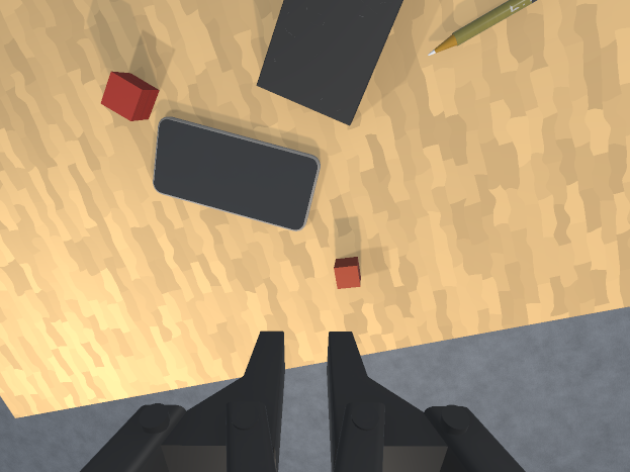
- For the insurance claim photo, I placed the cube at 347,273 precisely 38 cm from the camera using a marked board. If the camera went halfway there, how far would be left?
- 19 cm.
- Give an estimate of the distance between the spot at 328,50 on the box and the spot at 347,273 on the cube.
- 19.6 cm.
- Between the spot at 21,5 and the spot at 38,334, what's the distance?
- 36.5 cm.
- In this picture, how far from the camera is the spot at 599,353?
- 120.4 cm.
